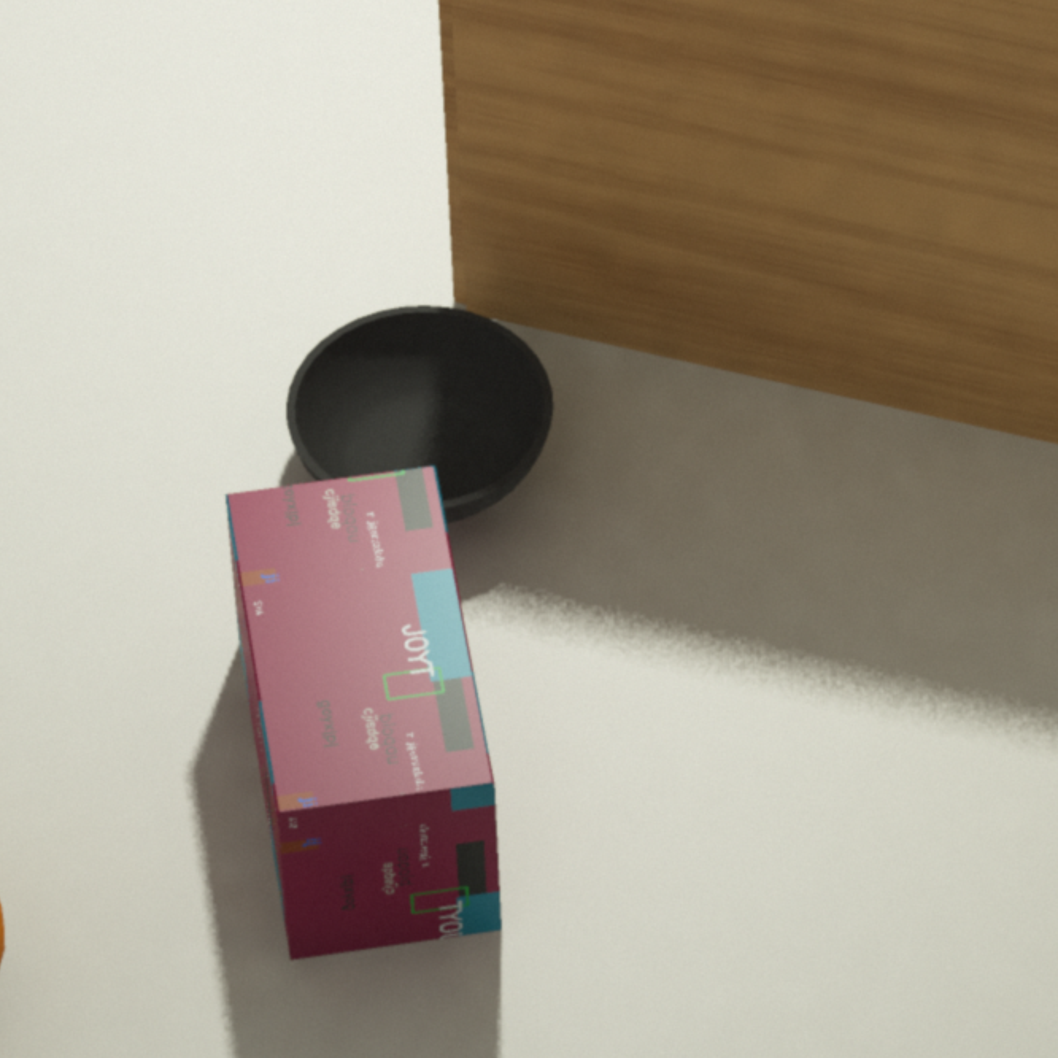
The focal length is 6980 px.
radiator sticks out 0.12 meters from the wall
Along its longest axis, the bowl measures 0.08 meters.
